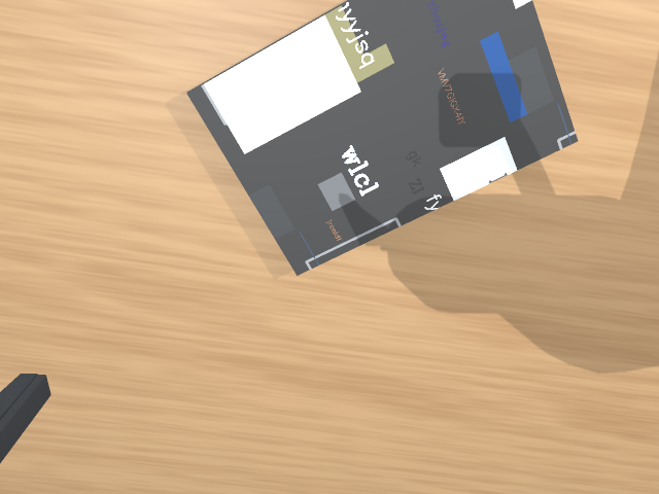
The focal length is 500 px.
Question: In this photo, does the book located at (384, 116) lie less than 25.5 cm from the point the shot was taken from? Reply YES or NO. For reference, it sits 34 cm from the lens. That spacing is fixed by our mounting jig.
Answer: NO

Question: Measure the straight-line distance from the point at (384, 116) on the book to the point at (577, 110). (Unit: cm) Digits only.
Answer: 14.2

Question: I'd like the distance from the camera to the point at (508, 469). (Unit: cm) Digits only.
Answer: 48.8

